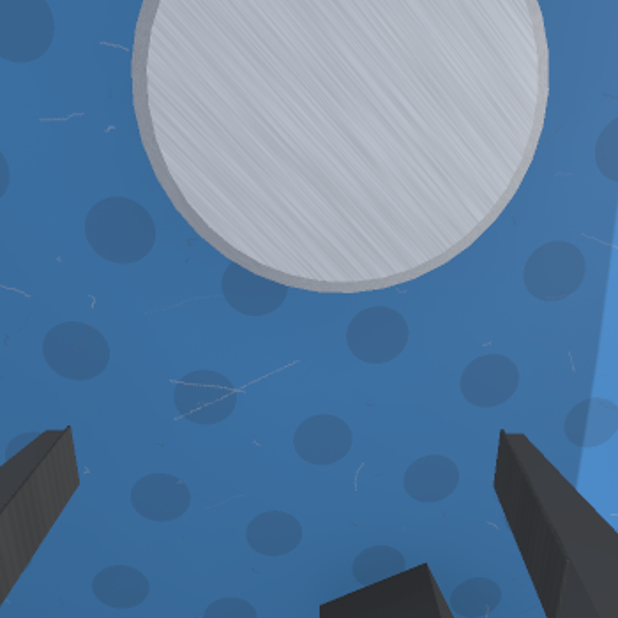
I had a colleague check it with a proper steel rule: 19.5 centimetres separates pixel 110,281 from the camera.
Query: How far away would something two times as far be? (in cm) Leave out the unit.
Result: 39
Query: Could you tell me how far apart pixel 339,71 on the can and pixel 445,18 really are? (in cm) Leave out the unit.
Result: 2.9
